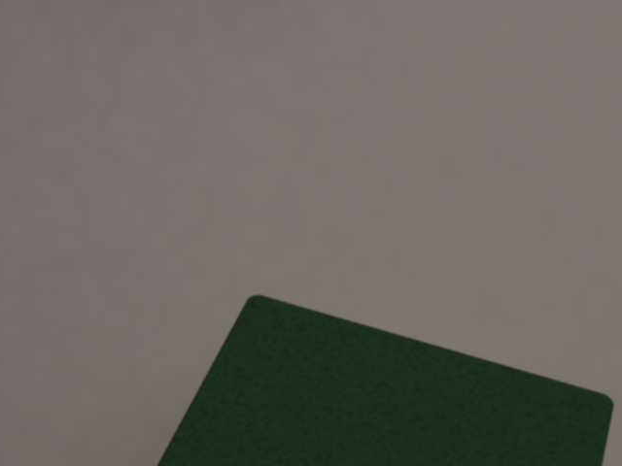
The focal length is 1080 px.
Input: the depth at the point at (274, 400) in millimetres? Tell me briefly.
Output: Estimated at 253 mm.
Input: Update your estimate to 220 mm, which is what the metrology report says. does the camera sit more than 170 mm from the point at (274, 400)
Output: Yes
